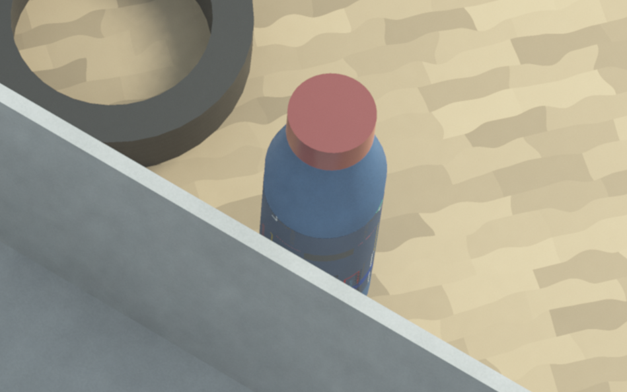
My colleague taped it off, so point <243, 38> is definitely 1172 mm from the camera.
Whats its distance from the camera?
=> 1172 mm
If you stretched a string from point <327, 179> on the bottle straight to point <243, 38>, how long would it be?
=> ~137 mm
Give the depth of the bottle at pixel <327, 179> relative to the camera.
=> ~1050 mm
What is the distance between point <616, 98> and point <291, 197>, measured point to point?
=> ~186 mm
